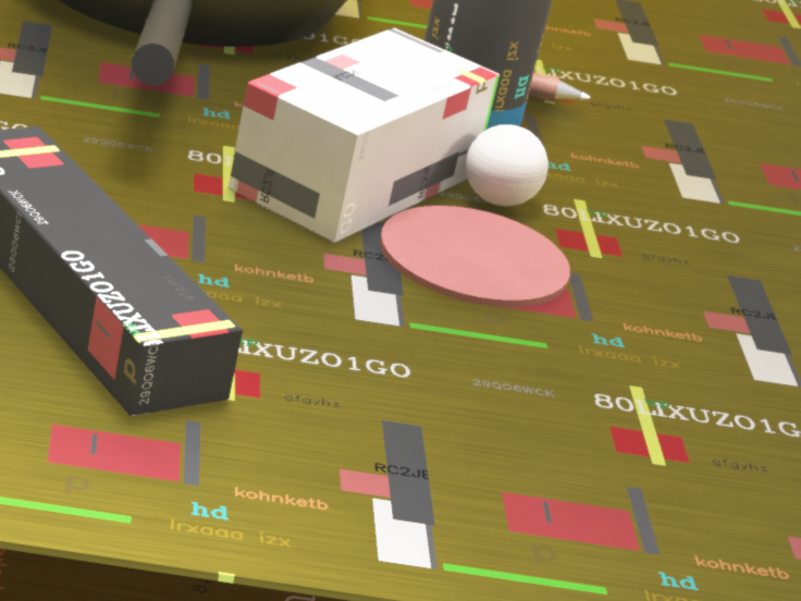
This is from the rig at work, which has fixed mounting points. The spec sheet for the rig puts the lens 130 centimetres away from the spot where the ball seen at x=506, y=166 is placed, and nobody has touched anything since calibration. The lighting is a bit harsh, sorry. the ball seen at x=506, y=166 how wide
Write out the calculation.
Distance from the camera = 130.0 cm (your figure)
Edges: (466, 165), (546, 165)
Size in pixels = 546 − 466 = 80 px
Focal length ≈ 2260 px
Physical size = distance from the camera × size in pixels / focal length = 130.0 × 80 / 2260 = 4.6 cm
